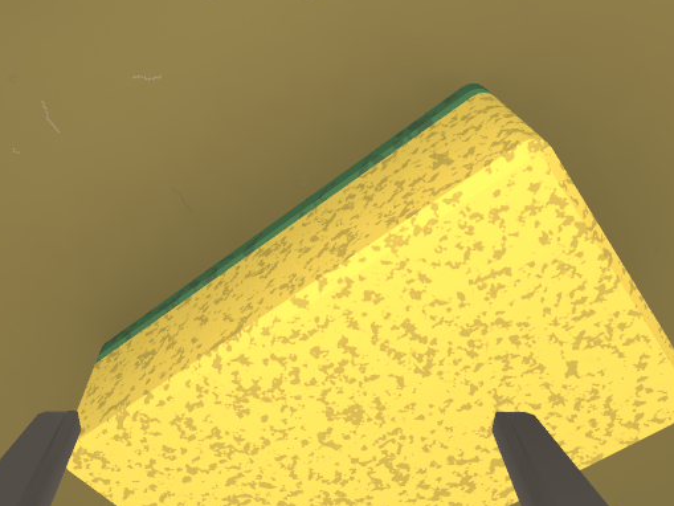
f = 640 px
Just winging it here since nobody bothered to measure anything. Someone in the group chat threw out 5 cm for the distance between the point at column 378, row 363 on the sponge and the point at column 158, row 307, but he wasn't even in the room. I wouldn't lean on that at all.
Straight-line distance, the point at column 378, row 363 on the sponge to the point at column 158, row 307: 6 cm.
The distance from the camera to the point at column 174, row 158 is 13 cm.
